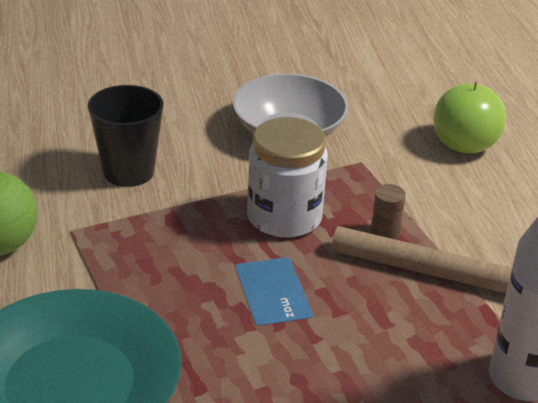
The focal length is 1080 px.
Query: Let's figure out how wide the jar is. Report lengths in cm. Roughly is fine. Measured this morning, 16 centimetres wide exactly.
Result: 16 centimetres
